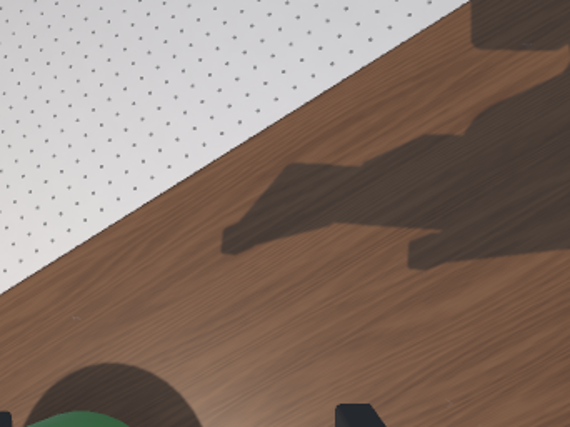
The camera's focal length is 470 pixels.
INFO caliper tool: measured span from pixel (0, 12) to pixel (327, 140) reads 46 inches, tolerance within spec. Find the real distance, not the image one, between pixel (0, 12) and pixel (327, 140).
46 inches
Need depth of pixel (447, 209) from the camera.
approximately 9.5 inches
